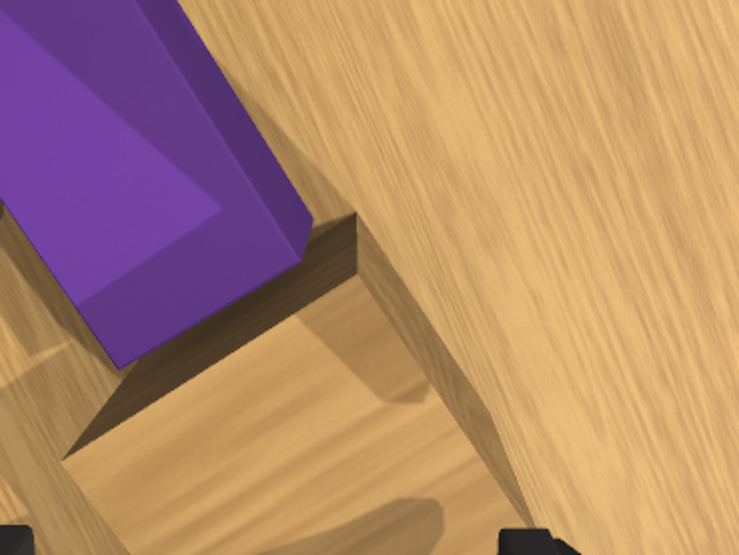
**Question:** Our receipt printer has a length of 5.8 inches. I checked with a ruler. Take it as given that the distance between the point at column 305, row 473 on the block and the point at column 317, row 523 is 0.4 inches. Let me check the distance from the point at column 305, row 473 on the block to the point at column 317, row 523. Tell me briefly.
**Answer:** 0.4 inches

